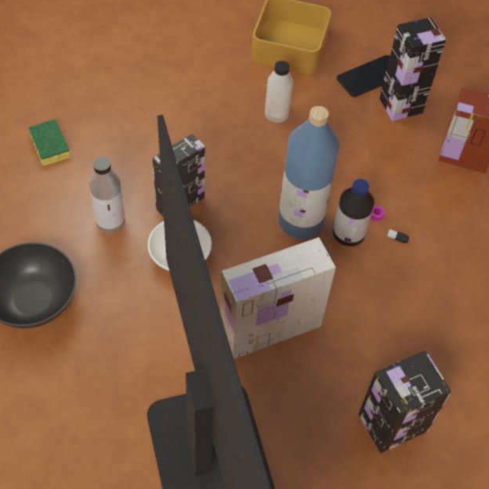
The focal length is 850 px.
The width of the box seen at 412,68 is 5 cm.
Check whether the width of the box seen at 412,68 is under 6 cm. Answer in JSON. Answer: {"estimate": true}
